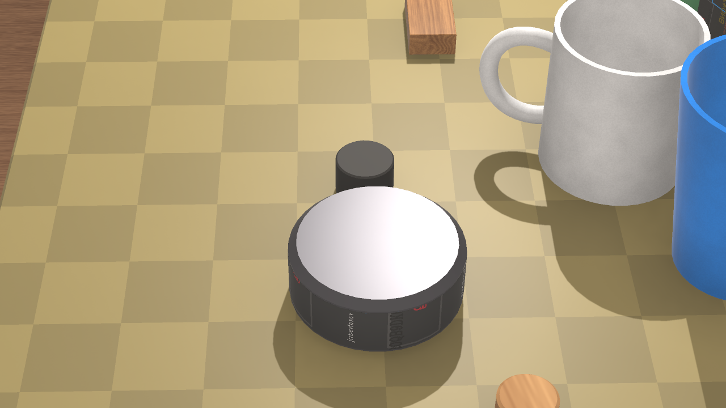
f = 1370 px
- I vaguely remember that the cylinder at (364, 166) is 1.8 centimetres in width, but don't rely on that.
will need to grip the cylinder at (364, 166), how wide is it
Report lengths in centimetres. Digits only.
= 3
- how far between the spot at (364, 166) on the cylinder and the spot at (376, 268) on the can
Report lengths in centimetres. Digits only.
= 8.9
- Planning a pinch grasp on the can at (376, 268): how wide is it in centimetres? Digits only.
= 8.3
